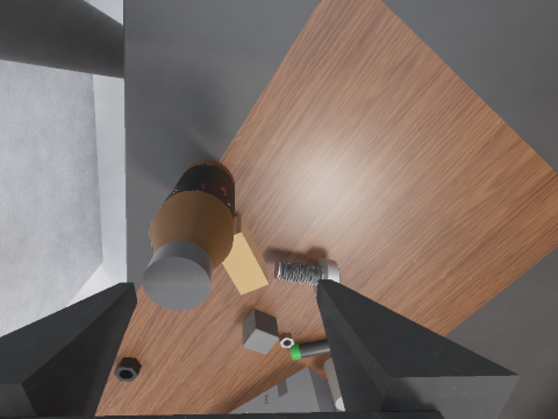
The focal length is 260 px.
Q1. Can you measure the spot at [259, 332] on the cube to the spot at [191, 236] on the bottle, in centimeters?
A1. ~19.8 centimetres

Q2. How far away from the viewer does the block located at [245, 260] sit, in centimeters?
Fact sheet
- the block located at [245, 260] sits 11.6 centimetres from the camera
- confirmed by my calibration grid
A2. 11.6 centimetres

